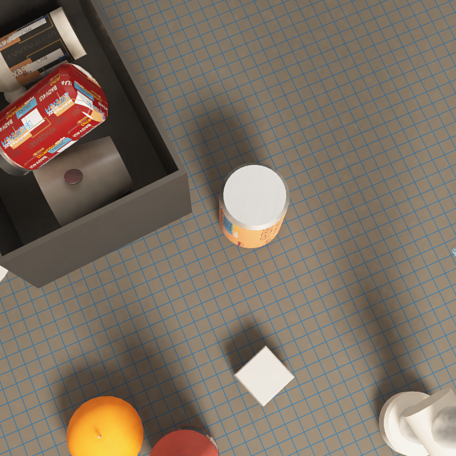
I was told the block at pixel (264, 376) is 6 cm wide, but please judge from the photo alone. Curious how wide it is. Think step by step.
Distance from the camera ≈ 84.5 cm
Endpoints: (248, 391), (279, 361)
Apparent span = sqrt((279 - 248)^2 + (391 - 361)^2) = 43 px
Focal length ≈ 780 px
Real span = distance from the camera * apparent span / focal length = 84.5 * 43 / 780 = 4.7 cm
